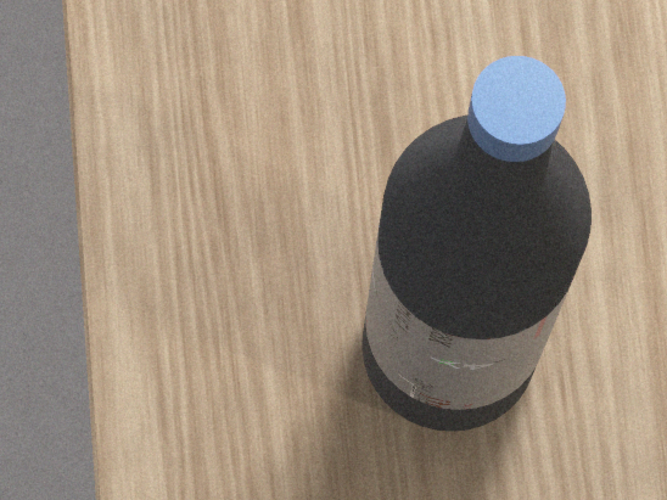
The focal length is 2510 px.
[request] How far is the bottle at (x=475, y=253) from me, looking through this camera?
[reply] 87.3 cm
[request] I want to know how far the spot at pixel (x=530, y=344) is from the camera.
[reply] 96.5 cm
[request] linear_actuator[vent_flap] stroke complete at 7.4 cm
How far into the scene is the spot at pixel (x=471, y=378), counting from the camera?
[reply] 98.7 cm
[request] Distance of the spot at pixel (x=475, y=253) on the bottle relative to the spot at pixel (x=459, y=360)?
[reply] 9.8 cm
